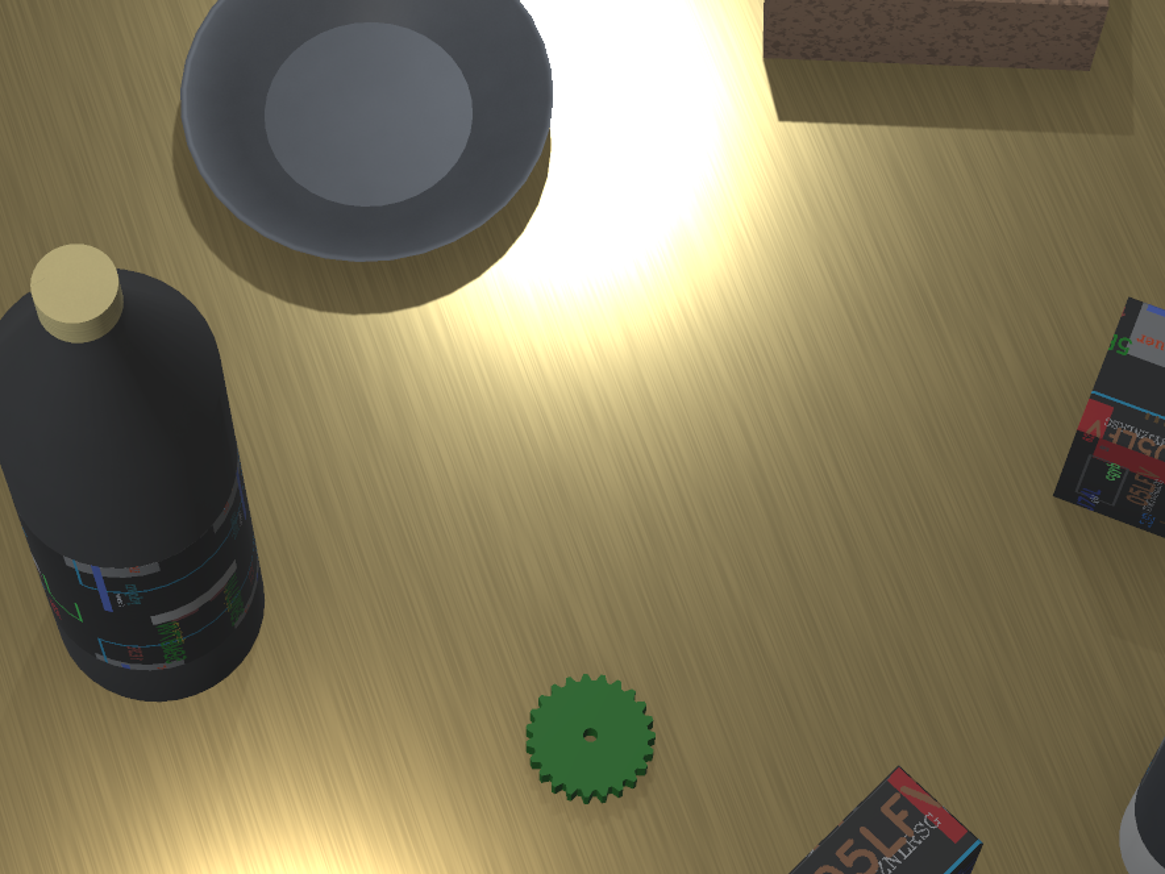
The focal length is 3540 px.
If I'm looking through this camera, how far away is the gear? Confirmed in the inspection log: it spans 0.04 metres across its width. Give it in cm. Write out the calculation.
Actual size = 4.0 cm, as given
Edge pixels: (529, 739), (654, 739)
Size in pixels = 654 - 529 = 125 px
Distance from the camera = focal length * actual size / size in pixels = 3540 * 4.0 / 125 = 113.3 cm
